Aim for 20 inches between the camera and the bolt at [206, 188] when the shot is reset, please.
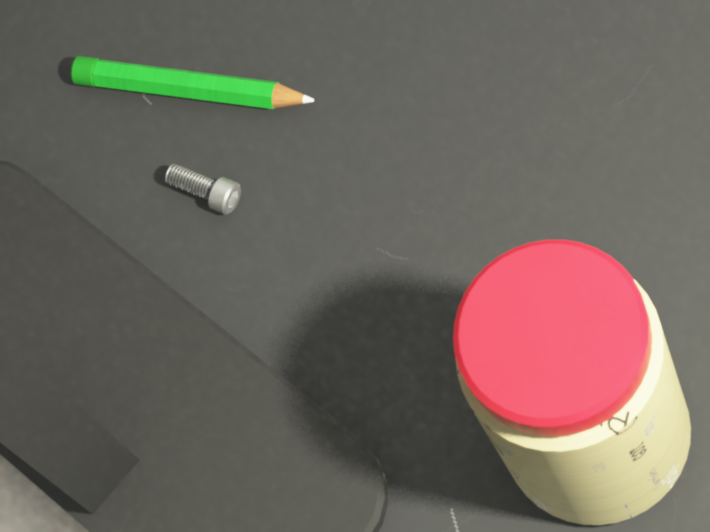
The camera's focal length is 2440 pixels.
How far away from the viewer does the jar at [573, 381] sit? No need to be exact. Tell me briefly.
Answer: Estimated at 28 inches.
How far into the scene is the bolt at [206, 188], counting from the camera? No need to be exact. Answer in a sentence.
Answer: The camera is 35 inches from the bolt at [206, 188].
